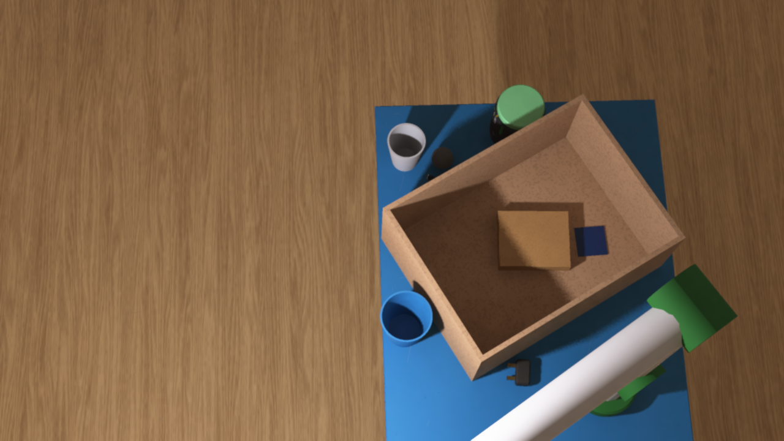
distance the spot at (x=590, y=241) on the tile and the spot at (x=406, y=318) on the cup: Roughly 0.36m in a straight line.
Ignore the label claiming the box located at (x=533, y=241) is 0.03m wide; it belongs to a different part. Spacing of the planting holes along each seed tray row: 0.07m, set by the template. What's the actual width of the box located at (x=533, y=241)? About 0.13m across.
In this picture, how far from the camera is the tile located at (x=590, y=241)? Looks like 2.11m.
